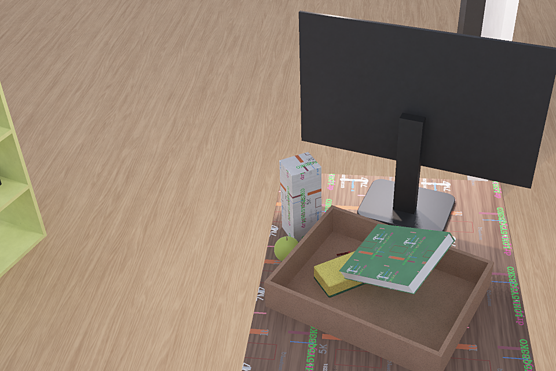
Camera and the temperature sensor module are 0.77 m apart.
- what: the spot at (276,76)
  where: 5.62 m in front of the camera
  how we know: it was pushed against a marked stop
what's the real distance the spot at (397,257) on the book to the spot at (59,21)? ~5.39 m
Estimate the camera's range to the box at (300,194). ~2.24 m
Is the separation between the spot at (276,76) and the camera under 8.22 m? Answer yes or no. yes
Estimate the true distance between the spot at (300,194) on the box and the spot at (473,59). ~0.64 m
